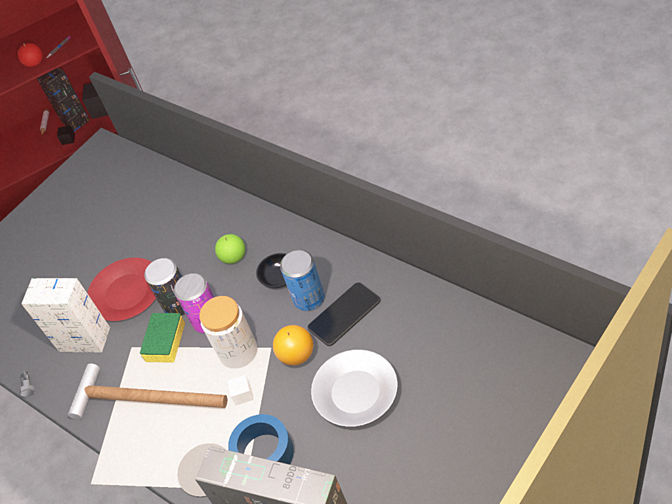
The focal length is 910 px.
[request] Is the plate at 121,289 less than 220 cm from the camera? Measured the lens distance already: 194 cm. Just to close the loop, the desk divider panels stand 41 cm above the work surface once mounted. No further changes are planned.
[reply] yes
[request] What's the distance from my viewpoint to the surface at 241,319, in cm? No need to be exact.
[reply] Seen from the camera, the surface at 241,319 lies at a depth of 168 cm.
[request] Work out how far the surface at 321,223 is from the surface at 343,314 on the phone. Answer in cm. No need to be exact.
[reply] Going straight from the surface at 343,314 on the phone to the surface at 321,223 covers 32 cm.
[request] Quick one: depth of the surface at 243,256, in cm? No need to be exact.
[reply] Seen from the camera, the surface at 243,256 lies at a depth of 194 cm.
